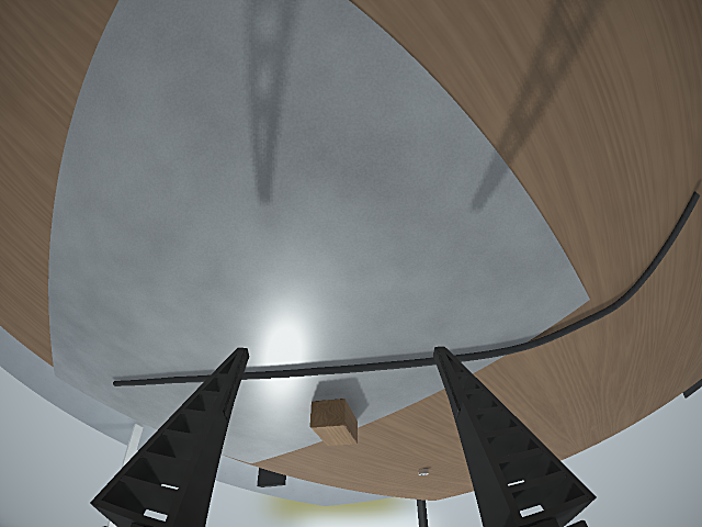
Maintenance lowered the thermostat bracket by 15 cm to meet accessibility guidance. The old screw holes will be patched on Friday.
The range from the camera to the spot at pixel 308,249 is 13 cm.
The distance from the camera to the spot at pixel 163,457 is 7 cm.
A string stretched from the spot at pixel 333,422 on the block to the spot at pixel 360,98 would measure 19 cm.
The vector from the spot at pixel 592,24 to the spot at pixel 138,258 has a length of 21 cm.
